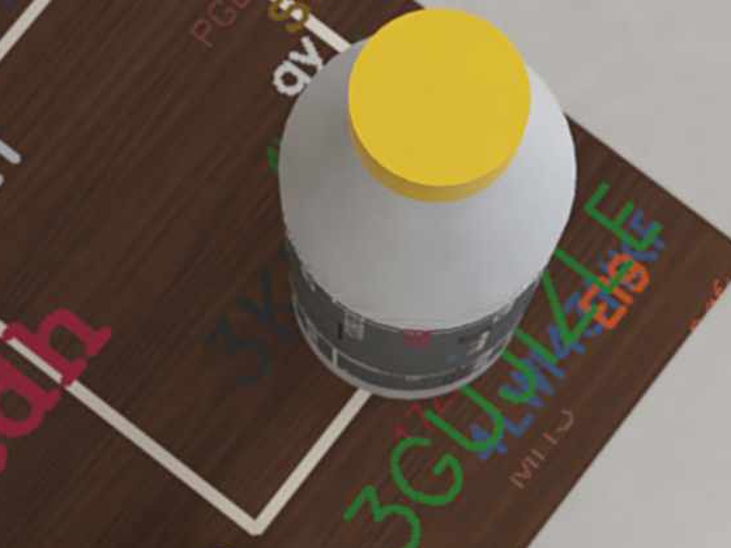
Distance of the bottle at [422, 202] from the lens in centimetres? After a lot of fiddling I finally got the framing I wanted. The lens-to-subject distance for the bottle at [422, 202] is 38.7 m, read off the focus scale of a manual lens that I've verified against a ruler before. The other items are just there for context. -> It looks closer to 38.7 centimeters, so I'd double-check that 38.7 m.
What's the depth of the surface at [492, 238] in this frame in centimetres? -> 40.1 centimeters
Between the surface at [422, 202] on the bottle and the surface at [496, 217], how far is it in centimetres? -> 1.7 centimeters
